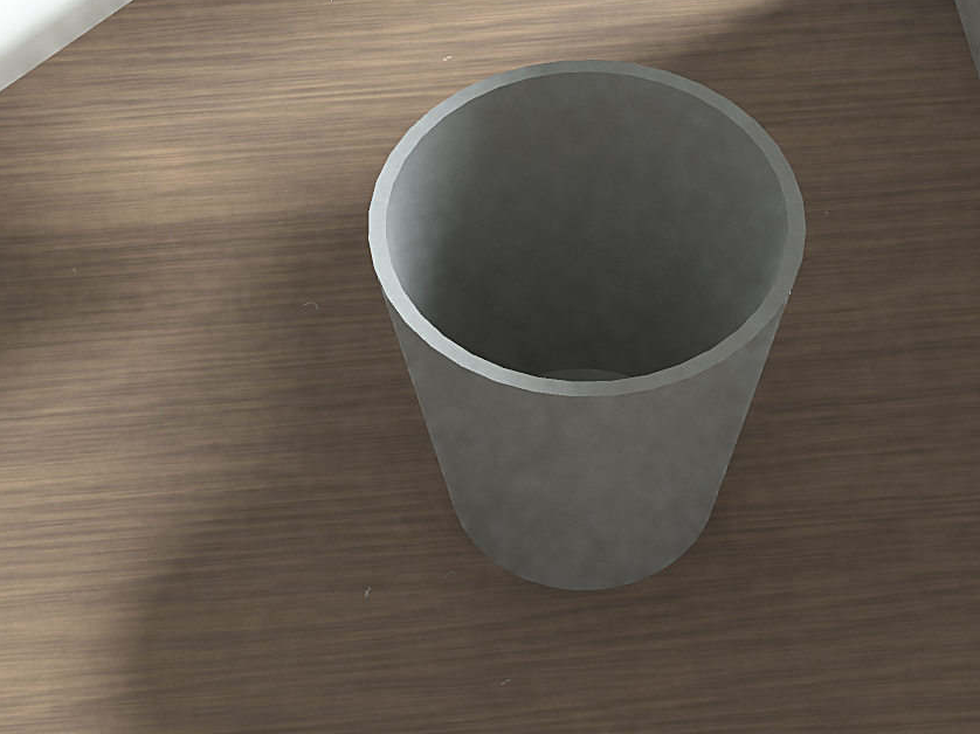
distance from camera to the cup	50.6 cm
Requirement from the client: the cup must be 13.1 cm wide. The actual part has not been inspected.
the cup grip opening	7.2 cm
